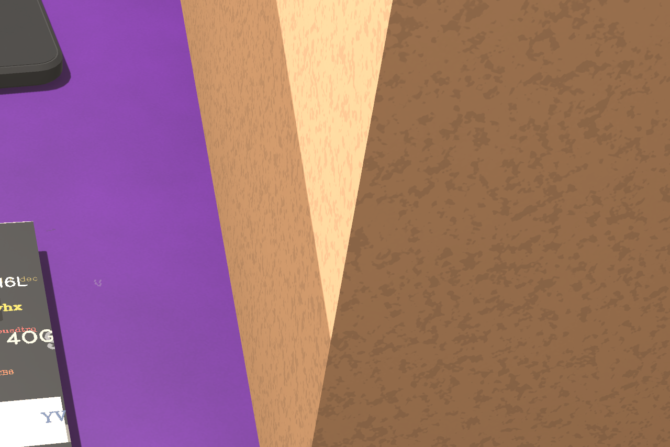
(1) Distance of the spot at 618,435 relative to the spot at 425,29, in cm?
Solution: Around 12.1cm, point to point.
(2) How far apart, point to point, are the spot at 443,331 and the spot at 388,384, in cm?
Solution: About 1.7cm apart.
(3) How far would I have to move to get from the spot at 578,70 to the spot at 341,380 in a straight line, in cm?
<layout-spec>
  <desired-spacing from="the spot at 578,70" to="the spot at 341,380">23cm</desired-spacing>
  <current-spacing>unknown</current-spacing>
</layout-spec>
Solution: Close to 8.3cm.
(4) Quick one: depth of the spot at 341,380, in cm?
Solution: It's roughly 30.4cm from the lens.
